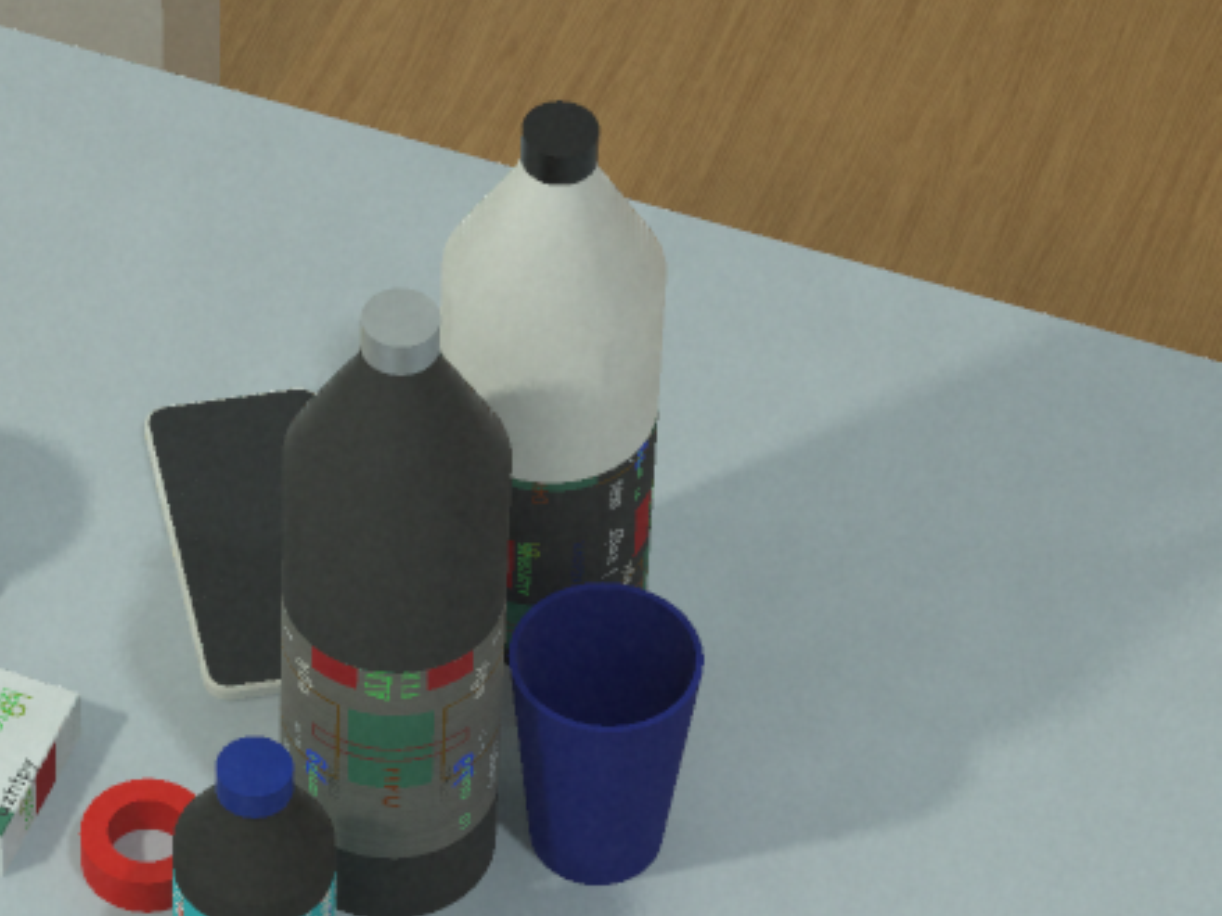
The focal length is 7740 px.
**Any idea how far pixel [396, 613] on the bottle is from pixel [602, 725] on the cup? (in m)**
I get 0.19 m.

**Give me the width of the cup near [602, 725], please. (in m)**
Something like 0.07 m.

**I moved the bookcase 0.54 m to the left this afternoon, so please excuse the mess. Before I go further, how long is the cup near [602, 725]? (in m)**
Roughly 0.13 m.

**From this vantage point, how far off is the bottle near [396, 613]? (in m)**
Around 2.97 m.

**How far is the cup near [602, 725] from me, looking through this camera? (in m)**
Its depth is about 3.13 m.

